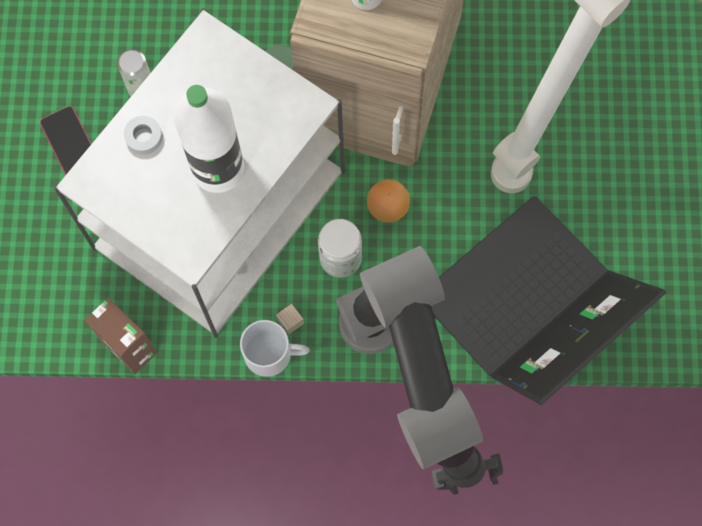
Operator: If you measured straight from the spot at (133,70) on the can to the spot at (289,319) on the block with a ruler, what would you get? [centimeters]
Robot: About 55cm
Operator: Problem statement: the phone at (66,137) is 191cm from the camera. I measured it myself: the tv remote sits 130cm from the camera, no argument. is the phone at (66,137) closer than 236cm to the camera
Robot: Yes
